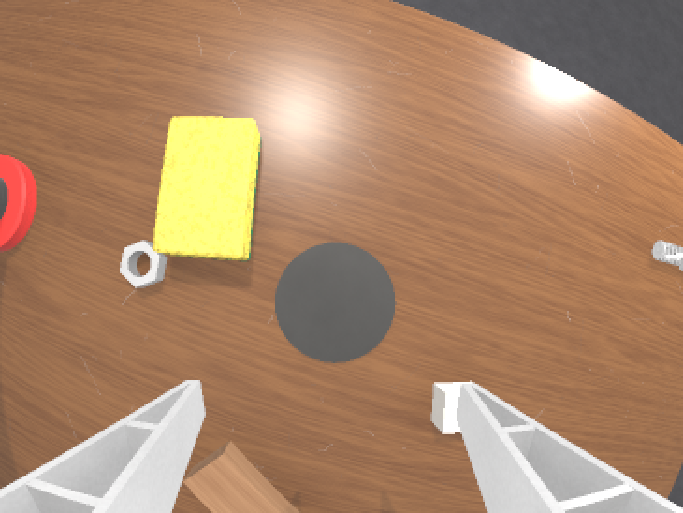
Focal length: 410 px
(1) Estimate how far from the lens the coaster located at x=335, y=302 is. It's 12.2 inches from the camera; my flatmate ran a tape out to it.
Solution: 12.2 inches
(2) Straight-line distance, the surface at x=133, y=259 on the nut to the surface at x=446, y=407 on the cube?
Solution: ~10.4 inches
